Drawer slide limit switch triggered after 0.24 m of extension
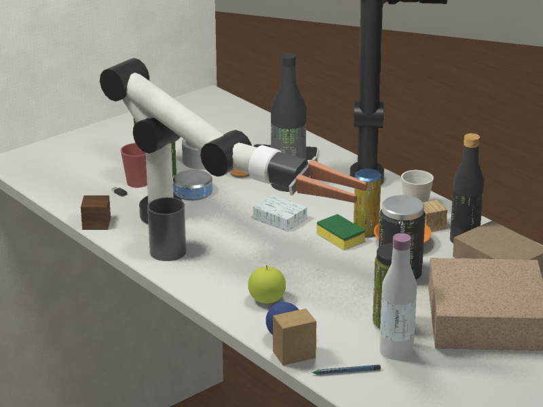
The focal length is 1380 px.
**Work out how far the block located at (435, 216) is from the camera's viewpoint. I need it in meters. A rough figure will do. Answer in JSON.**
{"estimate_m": 2.8}

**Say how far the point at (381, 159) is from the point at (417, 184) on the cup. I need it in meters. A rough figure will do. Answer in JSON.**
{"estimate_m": 2.4}

